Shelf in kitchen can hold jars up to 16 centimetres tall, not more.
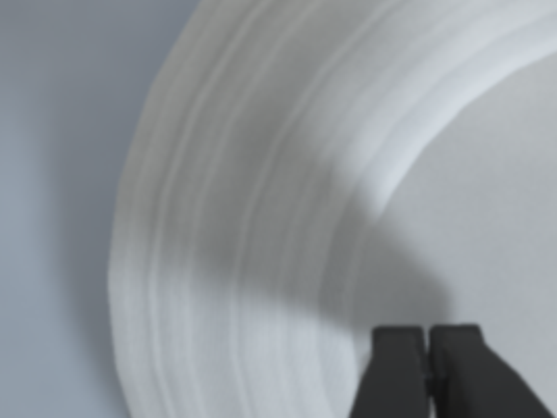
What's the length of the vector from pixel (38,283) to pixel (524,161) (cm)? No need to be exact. 12 centimetres
